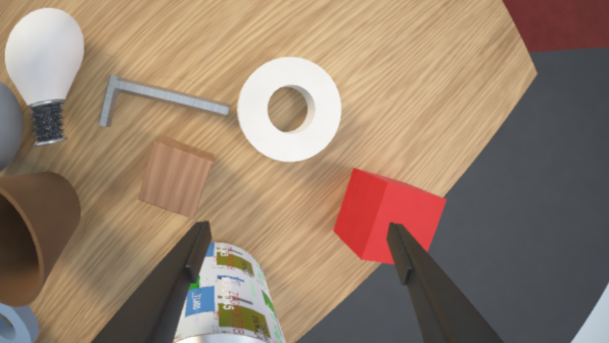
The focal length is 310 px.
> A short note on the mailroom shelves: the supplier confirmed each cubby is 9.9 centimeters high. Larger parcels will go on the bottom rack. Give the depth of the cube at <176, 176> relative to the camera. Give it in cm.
16.9 cm
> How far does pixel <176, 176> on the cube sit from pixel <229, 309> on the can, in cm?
8 cm
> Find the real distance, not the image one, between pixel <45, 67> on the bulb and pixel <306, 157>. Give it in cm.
17.3 cm
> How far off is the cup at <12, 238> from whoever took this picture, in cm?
14.6 cm
